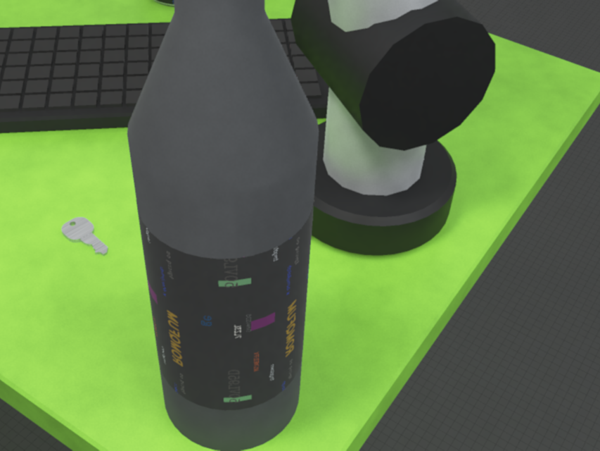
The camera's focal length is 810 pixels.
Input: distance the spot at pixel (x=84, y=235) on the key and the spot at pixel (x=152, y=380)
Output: 12.4 cm
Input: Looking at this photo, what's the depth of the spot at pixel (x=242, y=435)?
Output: 41.7 cm
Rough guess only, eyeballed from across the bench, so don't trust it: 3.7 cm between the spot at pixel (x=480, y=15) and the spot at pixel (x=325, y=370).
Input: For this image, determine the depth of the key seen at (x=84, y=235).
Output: 53 cm
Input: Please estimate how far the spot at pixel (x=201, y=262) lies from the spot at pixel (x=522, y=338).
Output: 137.3 cm
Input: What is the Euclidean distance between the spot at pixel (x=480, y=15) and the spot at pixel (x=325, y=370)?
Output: 217.8 cm
